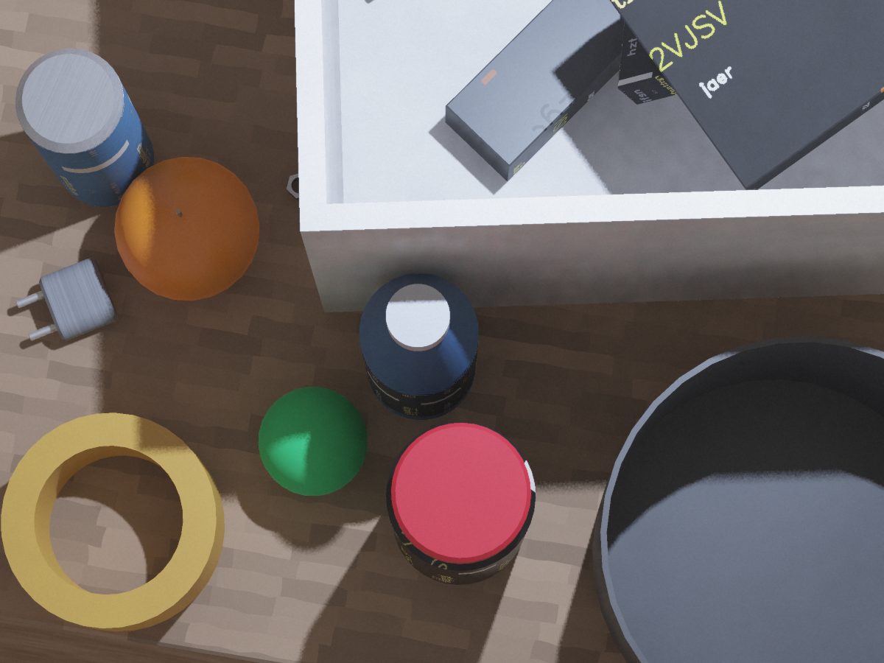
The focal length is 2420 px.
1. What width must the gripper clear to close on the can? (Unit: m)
0.053 m
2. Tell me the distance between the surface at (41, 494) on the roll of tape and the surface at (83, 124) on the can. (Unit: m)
0.198 m
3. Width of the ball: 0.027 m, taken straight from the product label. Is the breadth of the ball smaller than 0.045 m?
yes
